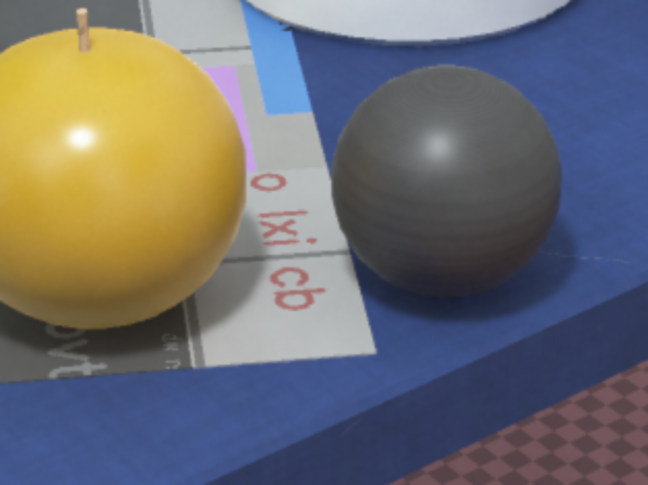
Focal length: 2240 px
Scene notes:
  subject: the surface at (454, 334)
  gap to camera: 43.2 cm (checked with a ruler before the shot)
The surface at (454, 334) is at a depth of 43.2 cm.
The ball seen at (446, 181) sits 41.3 cm from the camera.
